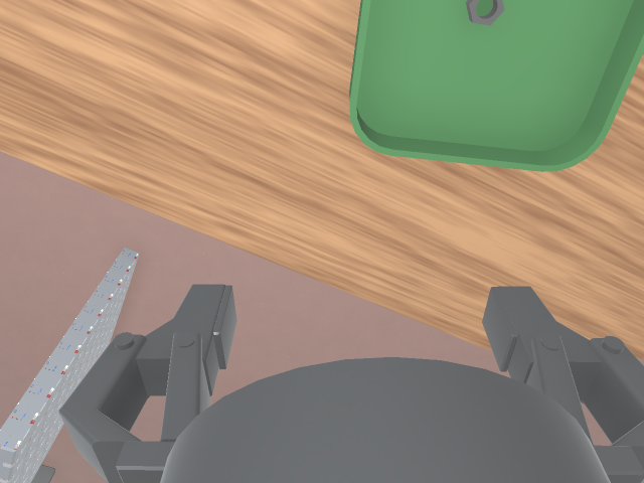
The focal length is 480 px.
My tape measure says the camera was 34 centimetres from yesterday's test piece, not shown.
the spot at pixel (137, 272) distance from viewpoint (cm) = 160
